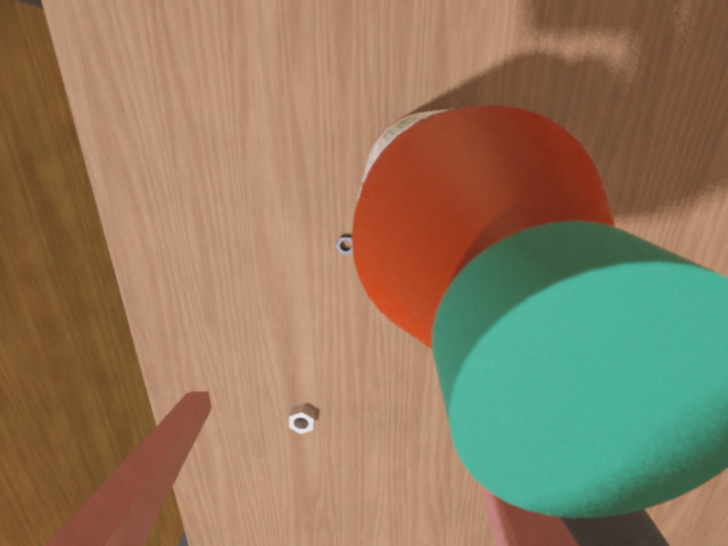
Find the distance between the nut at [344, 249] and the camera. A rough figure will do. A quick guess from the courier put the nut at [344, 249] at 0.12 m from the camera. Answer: 0.21 m
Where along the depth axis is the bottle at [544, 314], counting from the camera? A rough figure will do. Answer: 0.03 m
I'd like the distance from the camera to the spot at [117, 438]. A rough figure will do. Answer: 0.72 m
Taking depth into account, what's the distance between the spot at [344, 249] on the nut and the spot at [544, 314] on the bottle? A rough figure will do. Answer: 0.18 m
